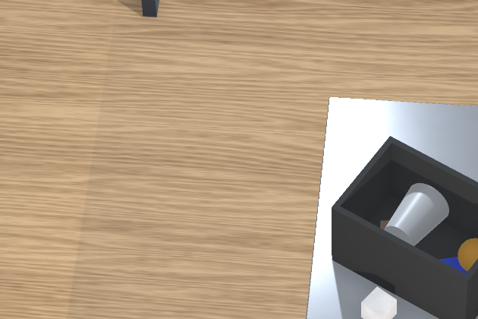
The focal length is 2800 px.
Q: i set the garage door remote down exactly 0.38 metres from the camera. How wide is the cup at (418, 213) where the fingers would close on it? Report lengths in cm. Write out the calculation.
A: Distance from the camera ~ 527.4 cm
Edges: (400, 203), (436, 226)
Apparent size = sqrt((436 - 400)**2 + (226 - 203)**2) = 43 px
Real size = distance from the camera * apparent size / focal length = 527.4 * 43 / 2800 = 8.1 cm
